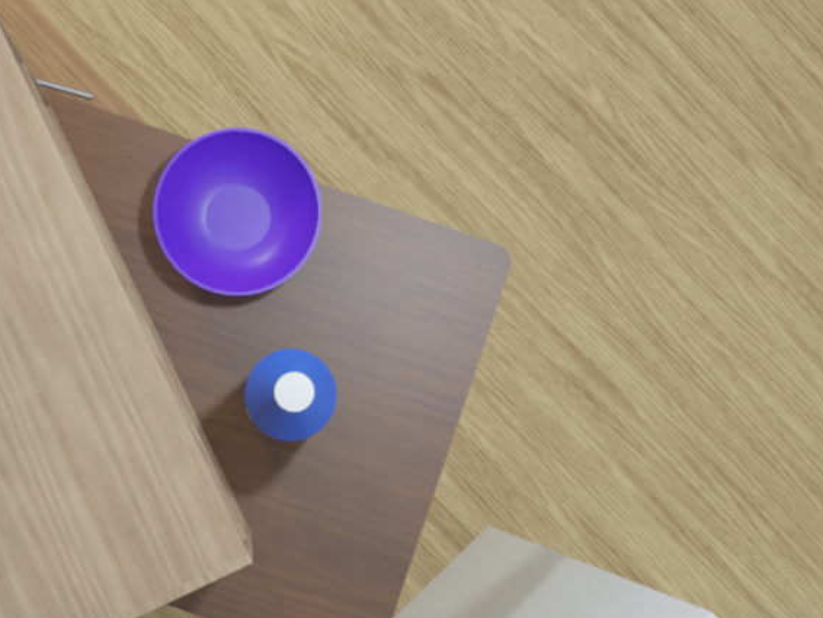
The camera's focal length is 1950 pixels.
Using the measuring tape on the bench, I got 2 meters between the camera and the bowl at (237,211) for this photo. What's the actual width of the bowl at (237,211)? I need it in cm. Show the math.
Distance = 200.0 cm (as stated)
Edges: (154, 211), (320, 211)
Size in the image = 320 - 154 = 166 px
Real size = distance * size in the image / focal length = 200.0 * 166 / 1950 = 17.0 cm
